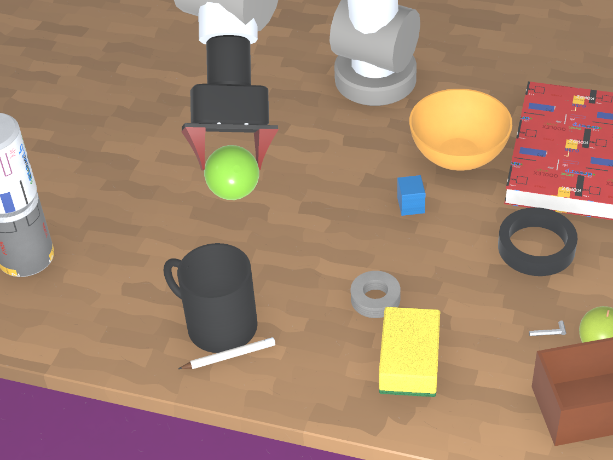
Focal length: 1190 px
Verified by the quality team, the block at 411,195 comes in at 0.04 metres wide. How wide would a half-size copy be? 0.02 metres
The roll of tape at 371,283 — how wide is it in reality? roughly 0.07 metres
